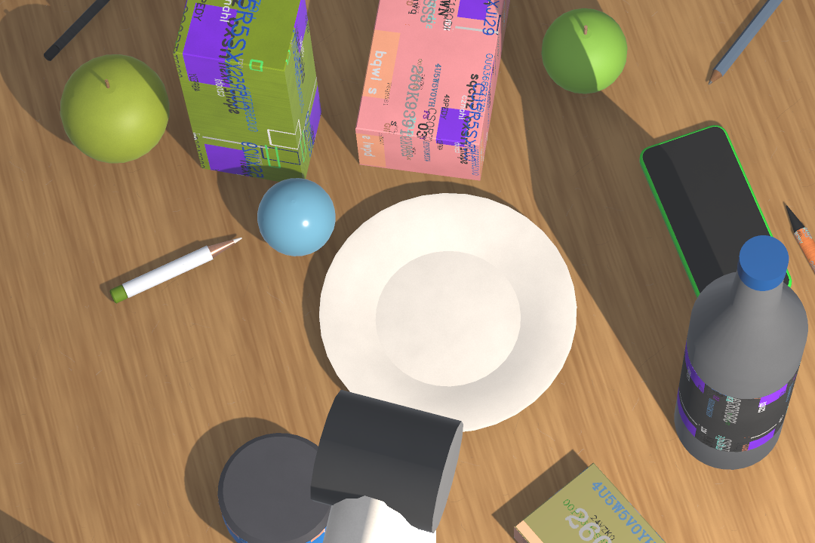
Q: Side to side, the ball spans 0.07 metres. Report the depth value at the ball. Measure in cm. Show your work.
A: Physical size = 7.0 cm (your figure)
Opposite edges: (268, 189), (323, 244)
Size in the image = √((323 - 268)² + (244 - 189)²) = 78 px
Focal length ≈ 2780 px
Depth = focal length · physical size / size in the image = 2780 · 7.0 / 78 = 249.5 cm
